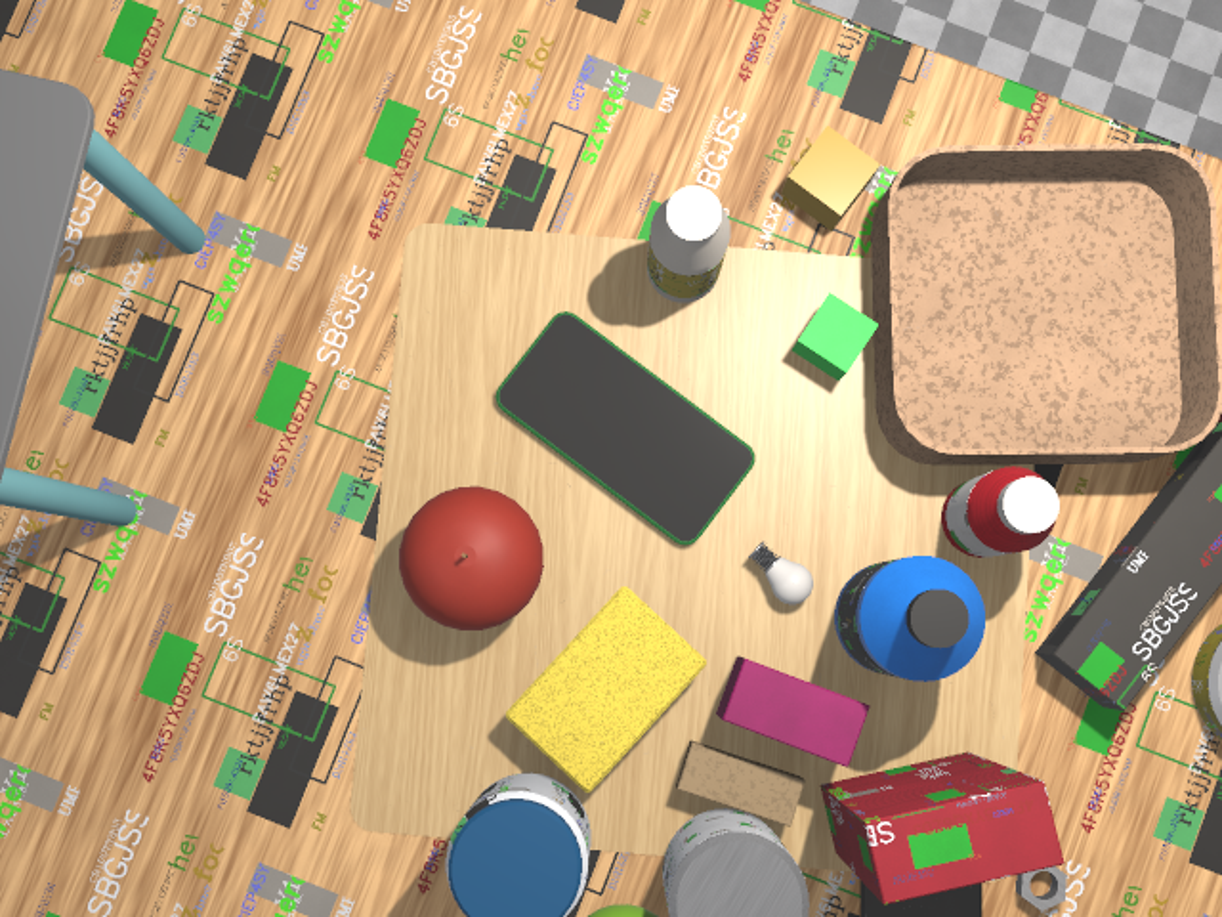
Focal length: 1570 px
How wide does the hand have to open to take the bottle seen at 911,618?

about 65mm

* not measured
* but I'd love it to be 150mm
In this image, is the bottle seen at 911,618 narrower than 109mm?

yes

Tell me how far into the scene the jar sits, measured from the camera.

about 812mm

